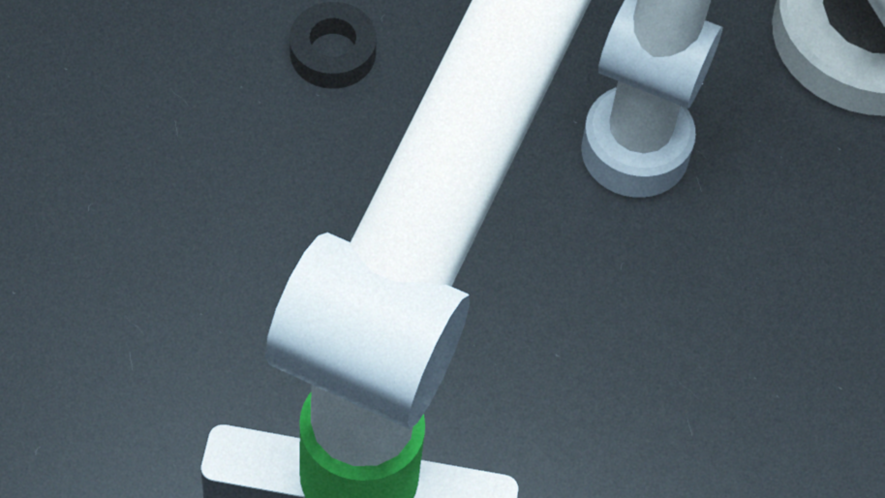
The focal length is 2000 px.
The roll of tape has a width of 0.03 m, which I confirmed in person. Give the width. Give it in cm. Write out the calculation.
True size ~ 3.0 cm (from the question)
No estimate is needed, so the answer is 3.0 cm.
